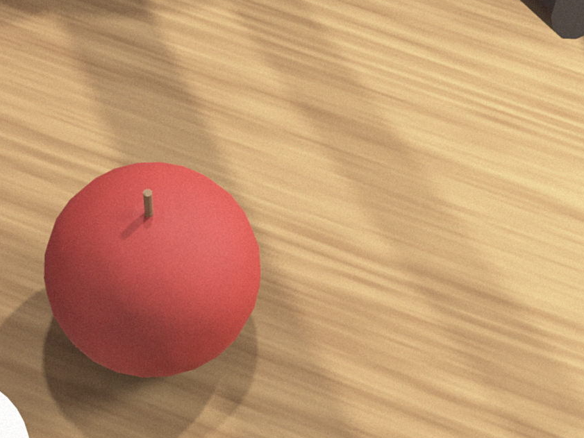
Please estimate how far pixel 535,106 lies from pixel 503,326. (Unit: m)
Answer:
roughly 0.09 meters
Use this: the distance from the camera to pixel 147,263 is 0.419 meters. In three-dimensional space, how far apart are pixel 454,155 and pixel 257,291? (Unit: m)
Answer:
roughly 0.103 meters
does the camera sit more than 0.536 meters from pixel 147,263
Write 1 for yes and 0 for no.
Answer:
0
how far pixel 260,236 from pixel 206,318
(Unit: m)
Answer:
roughly 0.072 meters
